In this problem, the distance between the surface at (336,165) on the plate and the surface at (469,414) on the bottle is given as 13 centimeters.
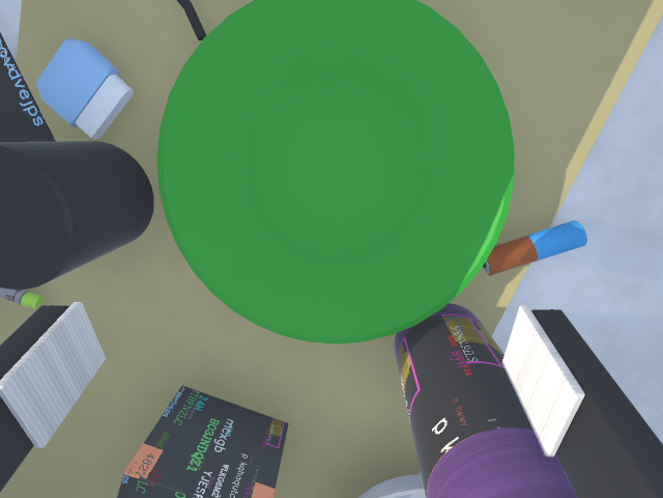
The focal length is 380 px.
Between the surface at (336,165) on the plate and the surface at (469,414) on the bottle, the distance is 13 centimeters.
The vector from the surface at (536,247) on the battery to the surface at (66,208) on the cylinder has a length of 21.5 centimeters.
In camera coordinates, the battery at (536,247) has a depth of 19.9 centimeters.
